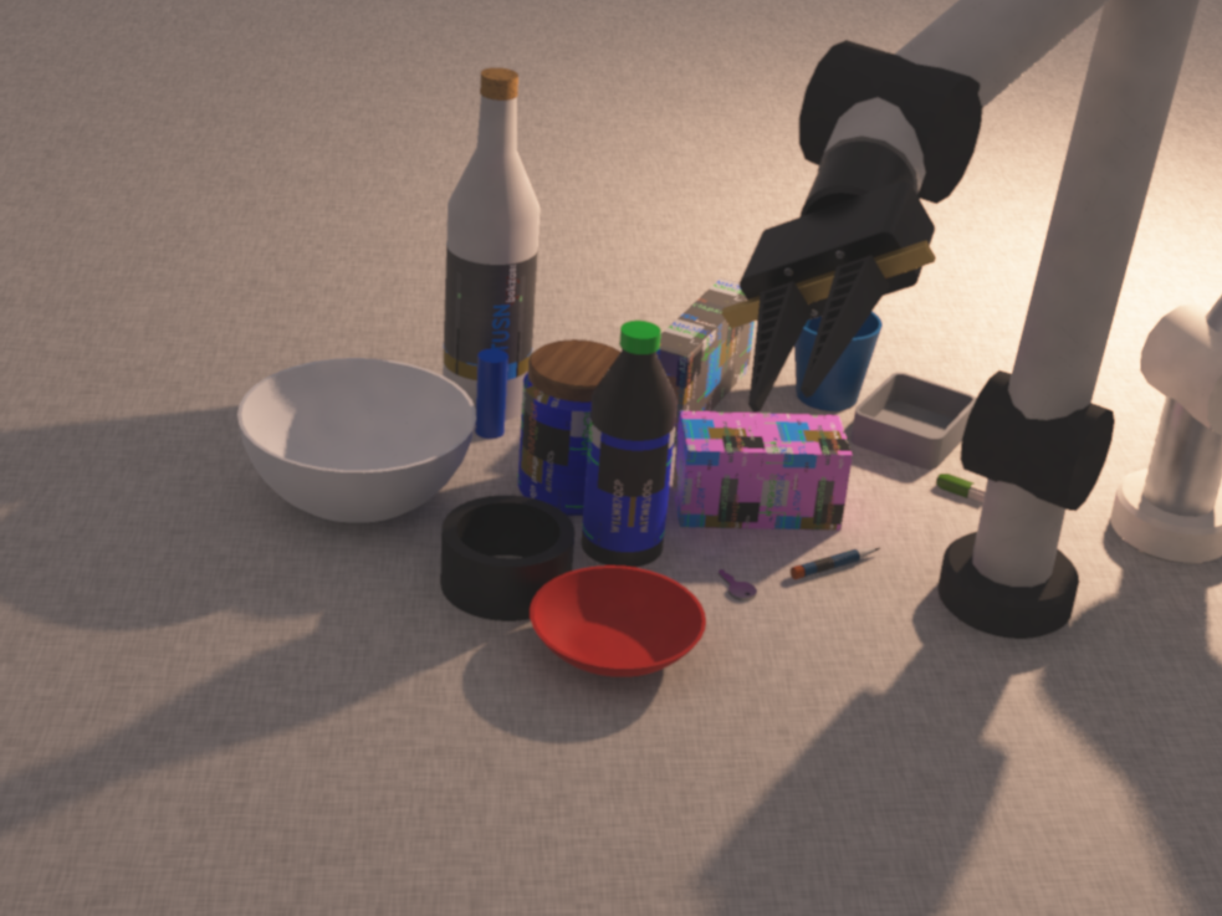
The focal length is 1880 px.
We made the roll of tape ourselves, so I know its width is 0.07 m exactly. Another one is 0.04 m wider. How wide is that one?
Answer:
Going by the figure you gave, it's 0.11 m.
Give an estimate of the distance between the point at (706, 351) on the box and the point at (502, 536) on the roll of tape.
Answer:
Straight line: 0.21 m.
